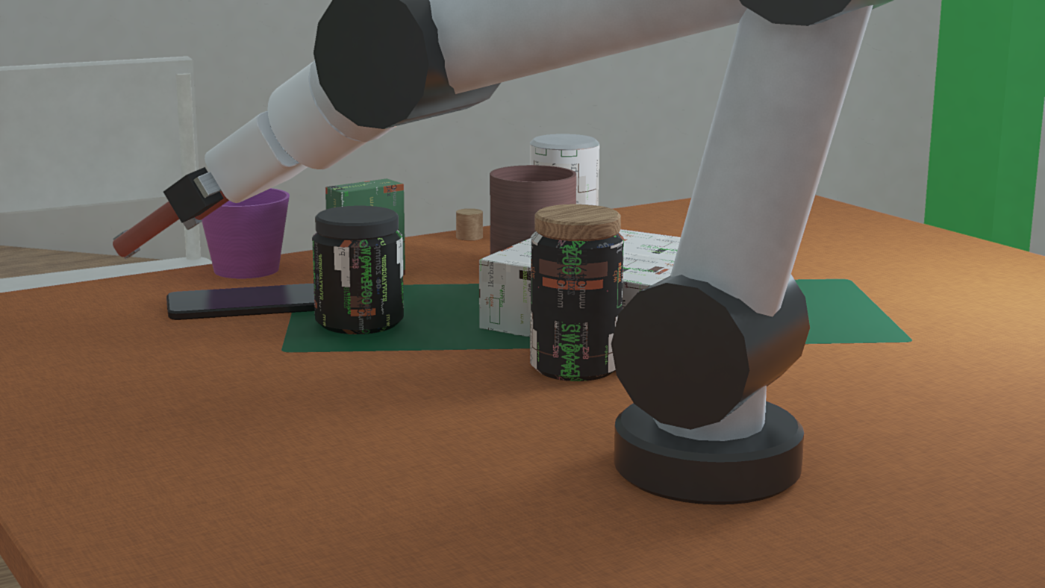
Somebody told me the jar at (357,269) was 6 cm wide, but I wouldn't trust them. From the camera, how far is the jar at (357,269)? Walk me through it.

True size ~ 7.6 cm
Edges: (313, 270), (402, 269)
Size in pixels = sqrt((402 - 313)**2 + (270 - 269)**2) = 89 px
Focal length ~ 1510 px
Distance = focal length * true size / size in pixels = 1510 * 7.6 / 89 = 128.9 cm
